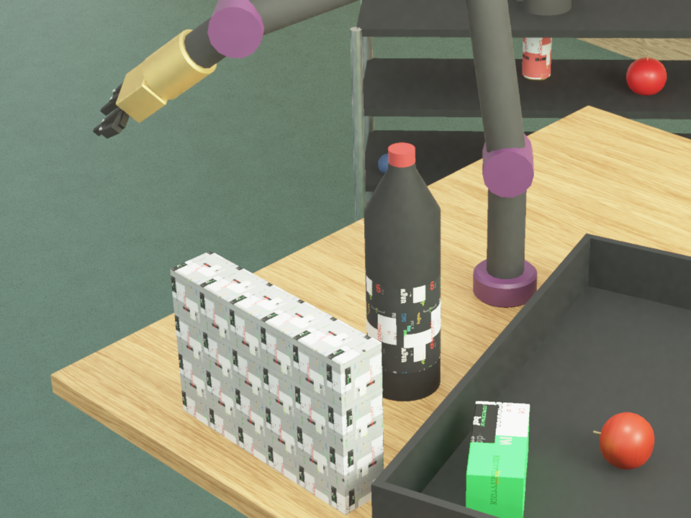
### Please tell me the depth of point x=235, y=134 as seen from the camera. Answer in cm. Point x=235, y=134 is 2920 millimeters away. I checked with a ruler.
292cm

